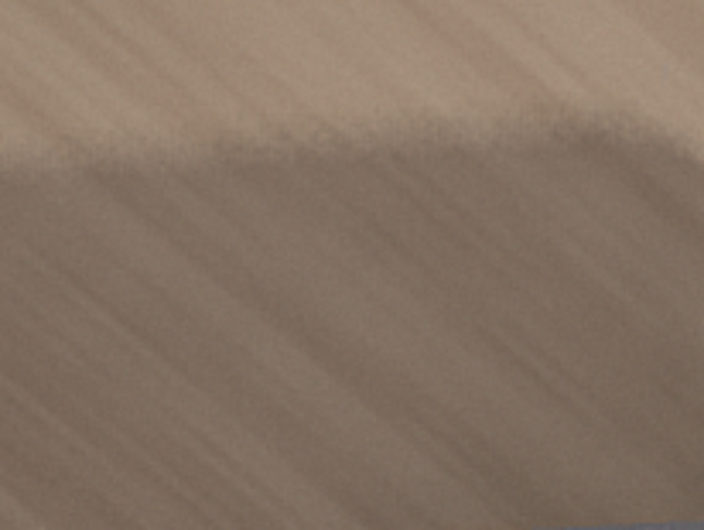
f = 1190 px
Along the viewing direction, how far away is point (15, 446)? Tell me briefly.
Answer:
Roughly 157 mm from the viewpoint.
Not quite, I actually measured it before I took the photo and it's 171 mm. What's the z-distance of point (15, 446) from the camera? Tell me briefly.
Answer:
171 mm.
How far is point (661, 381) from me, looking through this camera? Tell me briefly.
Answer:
It's 158 mm away.
